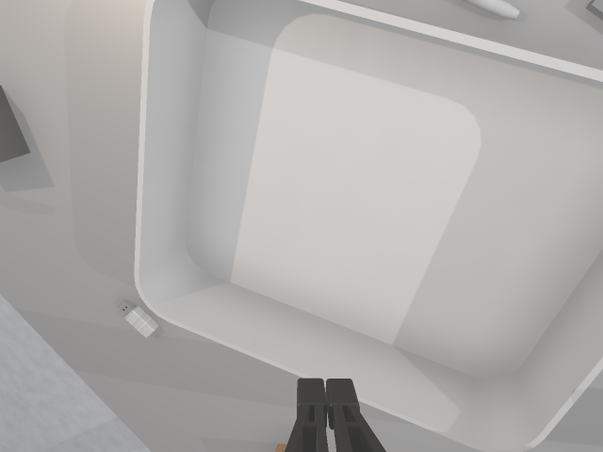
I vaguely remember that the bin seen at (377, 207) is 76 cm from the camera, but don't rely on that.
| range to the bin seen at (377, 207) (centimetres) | 30 |
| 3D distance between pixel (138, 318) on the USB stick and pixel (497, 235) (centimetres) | 33 |
